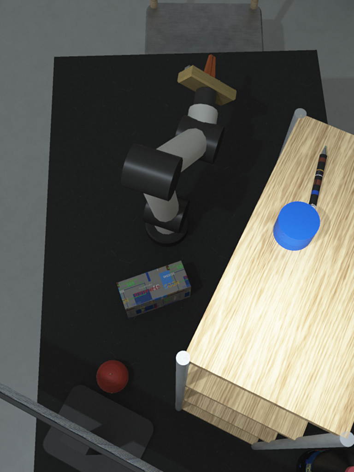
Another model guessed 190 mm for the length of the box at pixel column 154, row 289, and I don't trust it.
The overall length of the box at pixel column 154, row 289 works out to 162 mm.
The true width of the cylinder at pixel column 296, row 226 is 47 mm.
